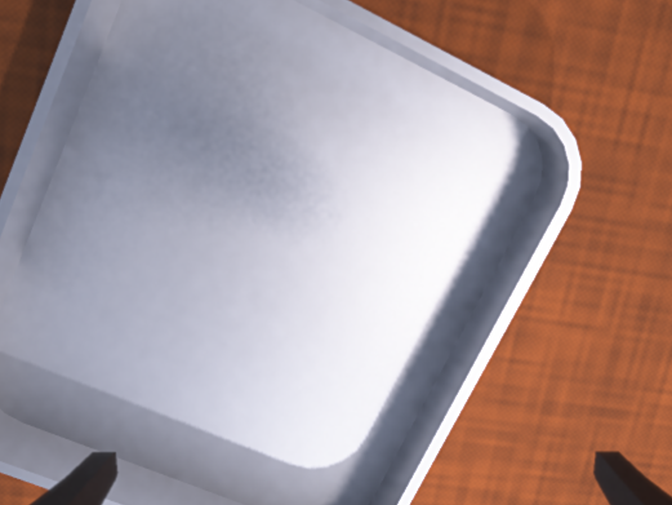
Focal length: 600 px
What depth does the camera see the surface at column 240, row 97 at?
about 0.162 m
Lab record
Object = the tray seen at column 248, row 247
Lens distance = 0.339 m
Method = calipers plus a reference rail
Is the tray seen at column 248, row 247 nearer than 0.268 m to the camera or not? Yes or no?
no
